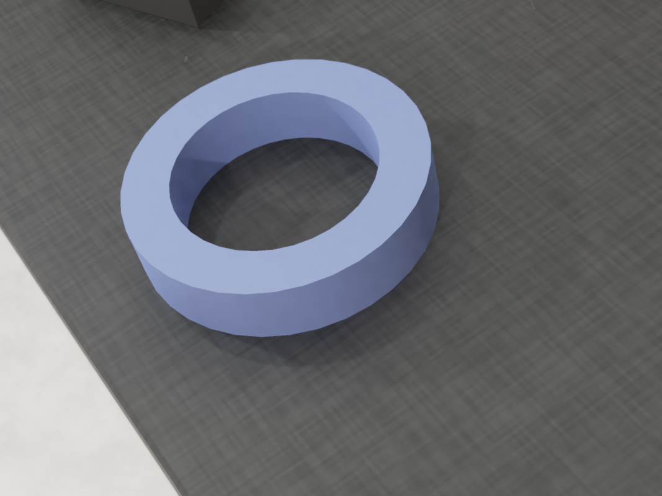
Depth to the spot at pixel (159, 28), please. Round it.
54 cm
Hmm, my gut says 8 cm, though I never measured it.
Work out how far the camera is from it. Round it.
54 cm
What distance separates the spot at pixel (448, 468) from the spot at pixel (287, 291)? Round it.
8 cm
